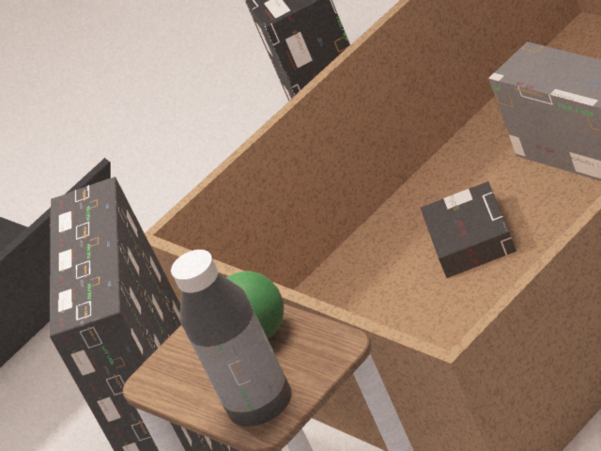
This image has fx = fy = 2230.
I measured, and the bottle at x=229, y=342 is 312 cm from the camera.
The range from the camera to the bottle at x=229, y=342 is 312 cm.
